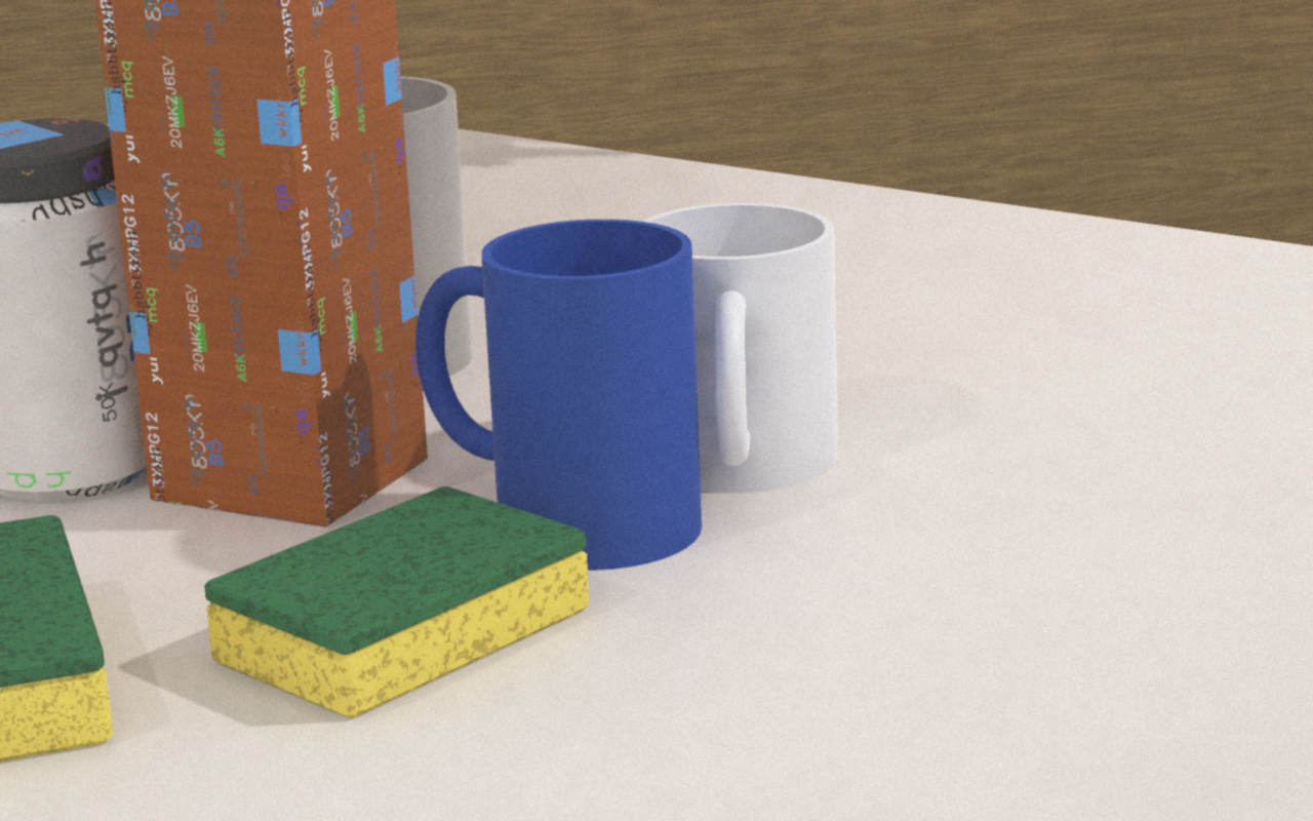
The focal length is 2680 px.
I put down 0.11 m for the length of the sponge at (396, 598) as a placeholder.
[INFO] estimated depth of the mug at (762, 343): 0.902 m.
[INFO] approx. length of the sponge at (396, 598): 0.113 m.
